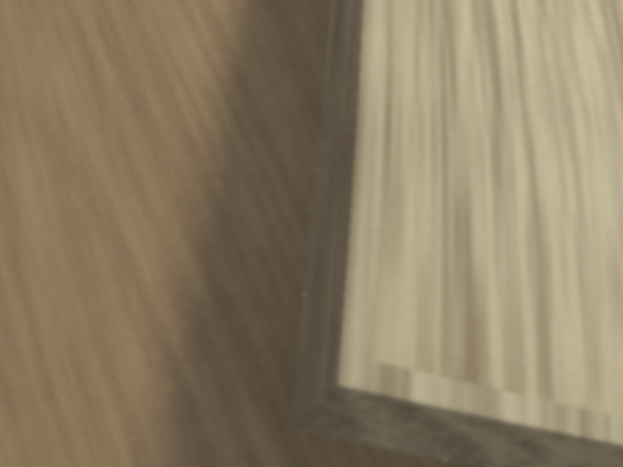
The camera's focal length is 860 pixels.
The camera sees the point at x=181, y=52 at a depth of 144 millimeters.
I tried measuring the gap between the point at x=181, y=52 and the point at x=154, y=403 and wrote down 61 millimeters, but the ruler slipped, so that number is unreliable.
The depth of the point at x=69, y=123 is 129 millimeters.
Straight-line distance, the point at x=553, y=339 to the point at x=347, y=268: 46 millimeters.
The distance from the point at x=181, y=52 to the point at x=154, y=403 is 62 millimeters.
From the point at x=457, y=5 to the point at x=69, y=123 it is 85 millimeters.
